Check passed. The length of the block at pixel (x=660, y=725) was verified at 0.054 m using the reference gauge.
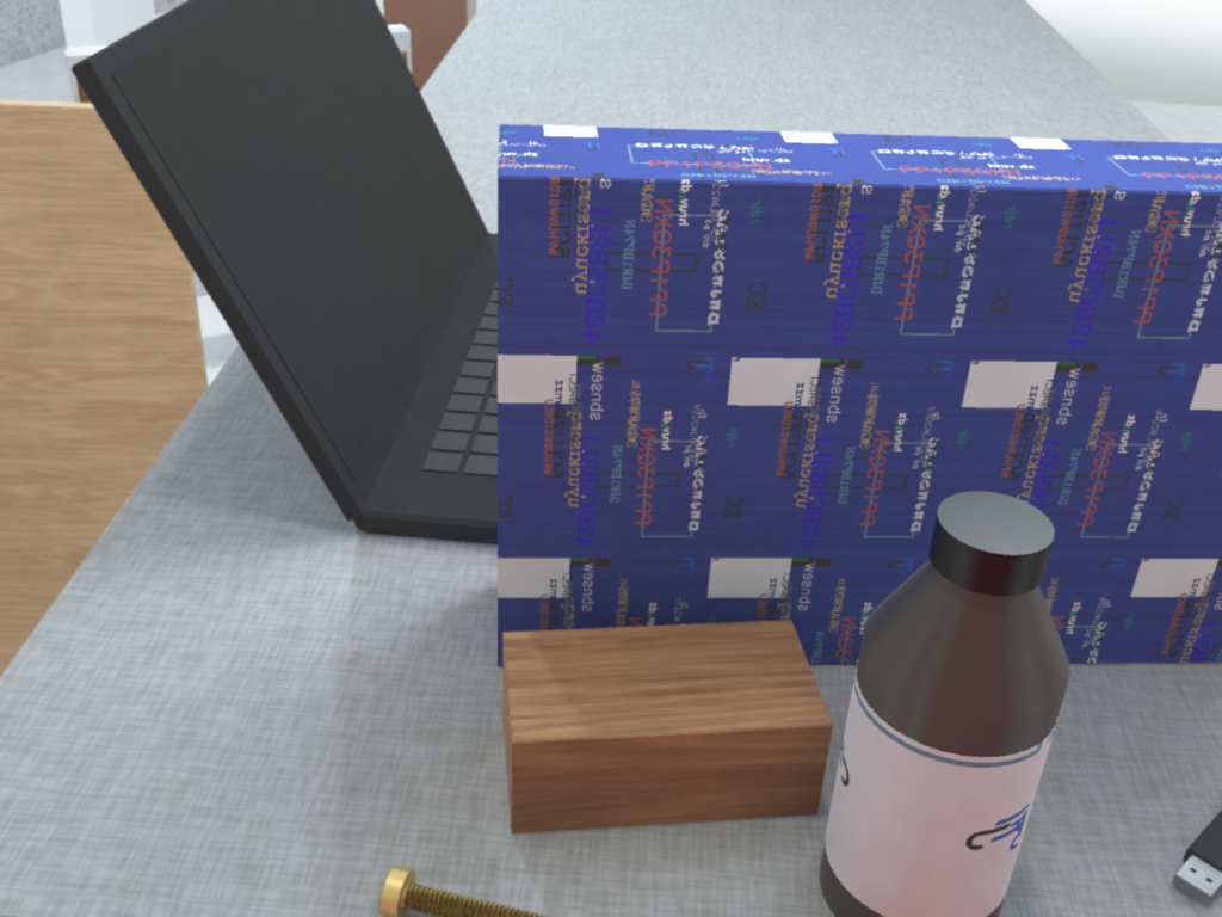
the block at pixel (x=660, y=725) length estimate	0.054 m
